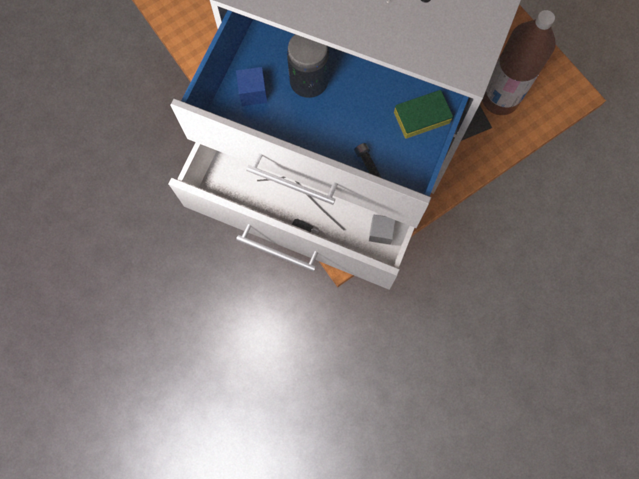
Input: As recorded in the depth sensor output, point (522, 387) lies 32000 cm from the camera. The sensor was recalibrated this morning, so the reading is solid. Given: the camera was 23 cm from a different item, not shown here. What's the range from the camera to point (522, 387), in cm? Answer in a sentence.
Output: Roughly 200.7 cm. The 32000 cm figure must have the wrong number or unit.
